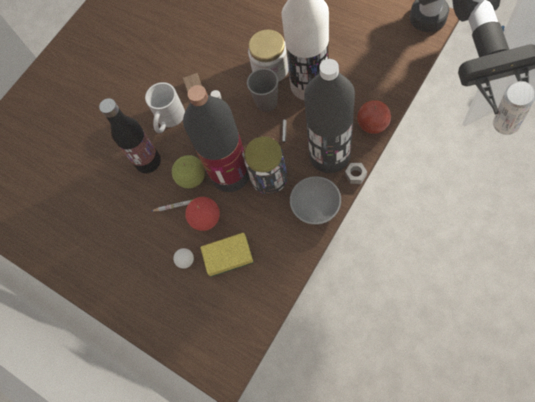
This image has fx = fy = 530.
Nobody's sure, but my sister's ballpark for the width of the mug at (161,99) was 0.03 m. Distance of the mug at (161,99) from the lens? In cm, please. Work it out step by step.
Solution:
Actual size ≈ 6.3 cm
Opposite edges: (152, 111), (178, 98)
Size in pixels = √((178 − 152)² + (111 − 98)²) = 29 px
Depth = focal length × actual size / size in pixels = 530 × 6.3 / 29 = 115.1 cm
